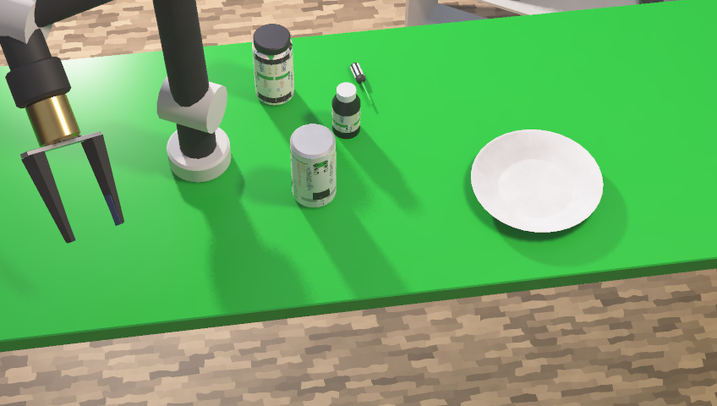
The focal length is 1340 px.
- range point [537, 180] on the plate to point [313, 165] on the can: 0.35 metres
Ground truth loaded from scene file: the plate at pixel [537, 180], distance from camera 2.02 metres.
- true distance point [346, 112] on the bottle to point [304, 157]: 0.16 metres
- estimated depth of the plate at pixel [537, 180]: 2.02 metres
